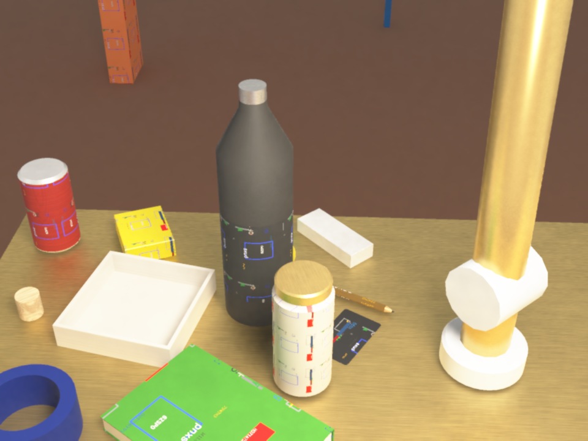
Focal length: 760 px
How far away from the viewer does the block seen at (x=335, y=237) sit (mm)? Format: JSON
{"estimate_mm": 1079}

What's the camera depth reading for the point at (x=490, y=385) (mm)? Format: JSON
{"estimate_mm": 868}

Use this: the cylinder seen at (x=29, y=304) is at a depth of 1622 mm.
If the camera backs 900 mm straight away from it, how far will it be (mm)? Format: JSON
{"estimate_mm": 2522}

